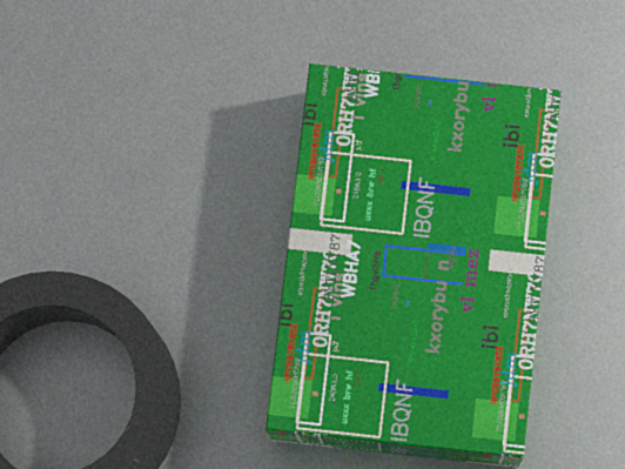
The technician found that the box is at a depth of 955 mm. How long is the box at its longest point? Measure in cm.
16.2 cm
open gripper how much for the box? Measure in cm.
10.8 cm
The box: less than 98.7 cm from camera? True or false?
true
